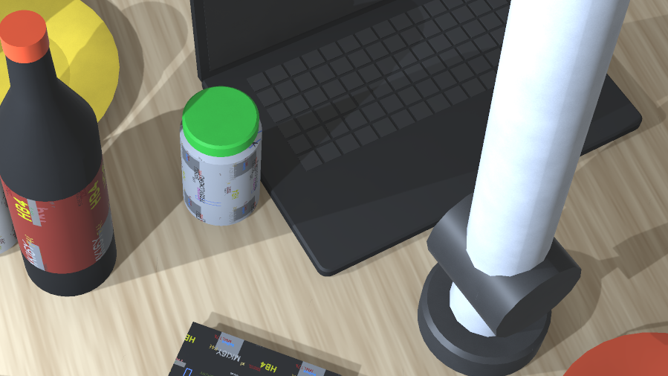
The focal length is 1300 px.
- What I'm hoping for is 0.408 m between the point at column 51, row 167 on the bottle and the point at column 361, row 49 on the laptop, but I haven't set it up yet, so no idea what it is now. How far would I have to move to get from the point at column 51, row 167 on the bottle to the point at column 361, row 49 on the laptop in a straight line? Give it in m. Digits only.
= 0.387
